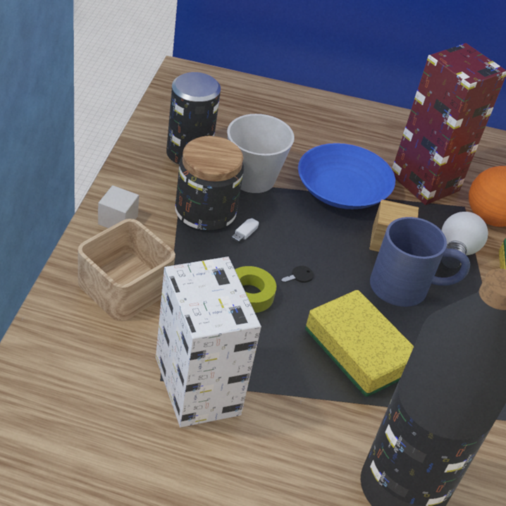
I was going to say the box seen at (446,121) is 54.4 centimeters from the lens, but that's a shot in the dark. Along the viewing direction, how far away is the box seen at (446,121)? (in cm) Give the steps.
Real span ≈ 21.1 cm
Opposite edges: (415, 196), (473, 49)
Apparent span = √((473 - 415)² + (196 - 49)²) = 158 px
Focal length ≈ 890 px
Distance = focal length · real span / apparent span = 890 · 21.1 / 158 = 118.9 cm
